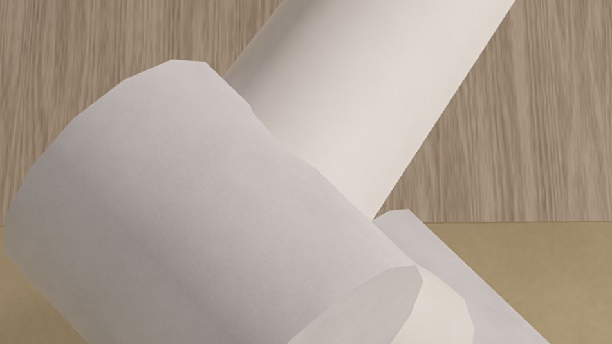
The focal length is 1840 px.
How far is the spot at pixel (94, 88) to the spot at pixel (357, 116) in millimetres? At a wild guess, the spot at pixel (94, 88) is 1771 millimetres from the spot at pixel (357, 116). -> 1284
